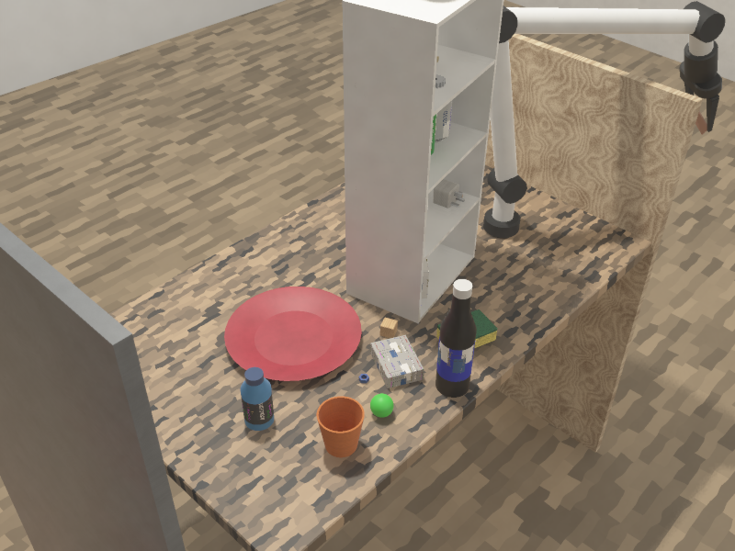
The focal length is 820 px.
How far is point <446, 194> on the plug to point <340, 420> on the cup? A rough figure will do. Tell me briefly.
About 49 centimeters, straight-line.
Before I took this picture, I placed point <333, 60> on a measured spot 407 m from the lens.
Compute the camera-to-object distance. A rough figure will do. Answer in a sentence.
Roughly 407 centimeters. The 407 m figure must have the wrong number or unit.
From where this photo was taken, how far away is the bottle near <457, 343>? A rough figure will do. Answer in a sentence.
The bottle near <457, 343> sits about 134 centimeters away.
